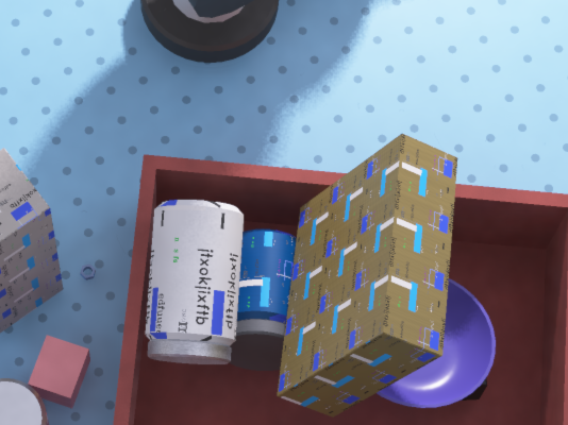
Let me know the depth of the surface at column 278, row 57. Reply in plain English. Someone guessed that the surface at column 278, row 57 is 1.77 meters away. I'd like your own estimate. The depth is 1.94 meters.
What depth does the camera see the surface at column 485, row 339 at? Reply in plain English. The surface at column 485, row 339 sits about 1.77 meters away.
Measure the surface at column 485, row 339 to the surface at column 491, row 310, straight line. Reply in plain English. Around 0.09 meters.
